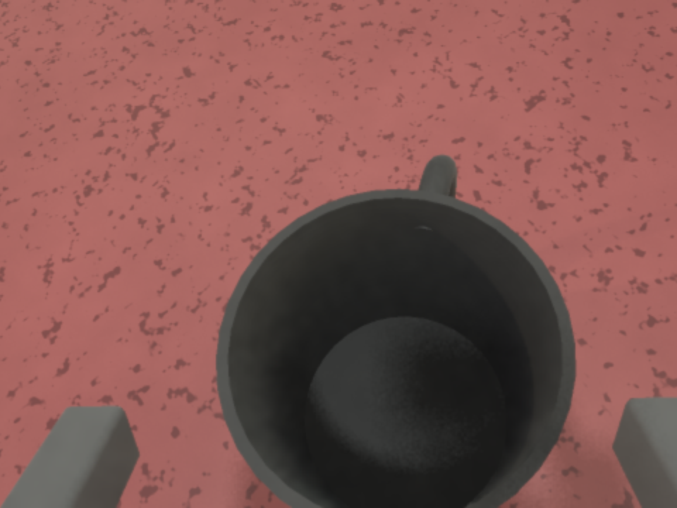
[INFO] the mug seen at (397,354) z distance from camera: 21.7 centimetres.
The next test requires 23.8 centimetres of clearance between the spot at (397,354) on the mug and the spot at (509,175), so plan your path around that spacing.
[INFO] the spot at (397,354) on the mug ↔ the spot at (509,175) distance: 10.8 centimetres.
